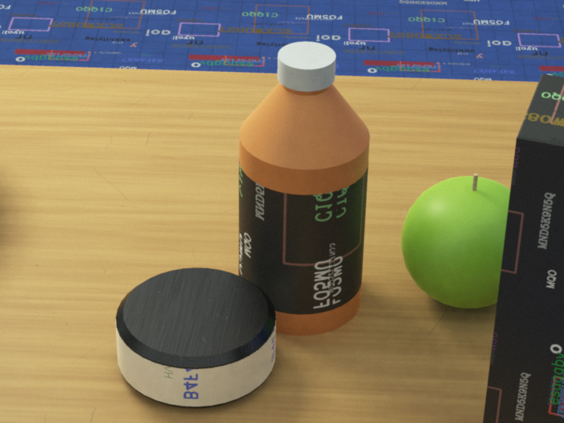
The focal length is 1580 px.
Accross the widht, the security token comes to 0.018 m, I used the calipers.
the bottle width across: 0.07 m
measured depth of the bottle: 0.82 m
